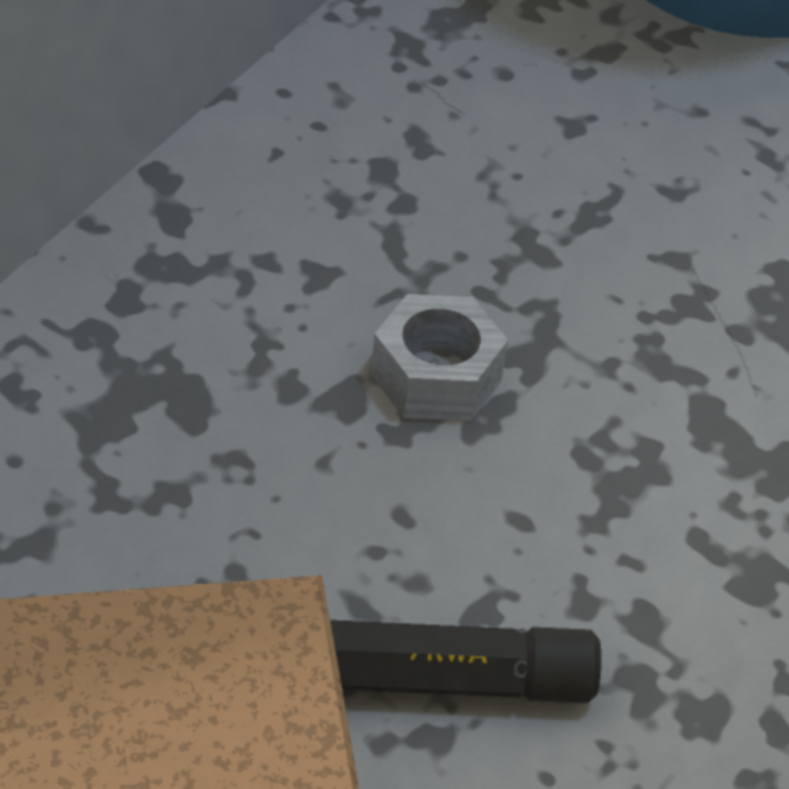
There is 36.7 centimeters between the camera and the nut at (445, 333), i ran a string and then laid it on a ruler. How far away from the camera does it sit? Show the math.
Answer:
Depth = 36.7 cm (given)
No estimate is needed, so the answer is 36.7 cm.
